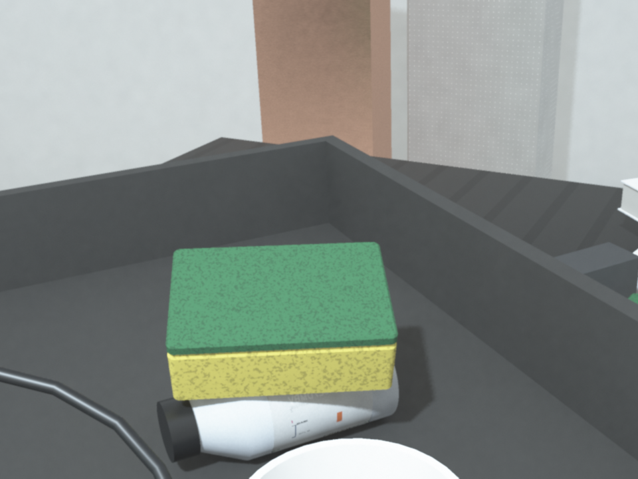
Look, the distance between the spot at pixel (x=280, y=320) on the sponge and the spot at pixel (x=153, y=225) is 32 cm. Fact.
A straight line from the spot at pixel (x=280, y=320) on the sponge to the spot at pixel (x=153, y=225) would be 32 cm long.
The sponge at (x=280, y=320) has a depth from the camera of 41.4 cm.
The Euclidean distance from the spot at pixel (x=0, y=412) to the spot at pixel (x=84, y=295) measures 15.8 cm.
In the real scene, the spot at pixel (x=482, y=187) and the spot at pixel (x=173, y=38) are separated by 235.1 cm, point to point.
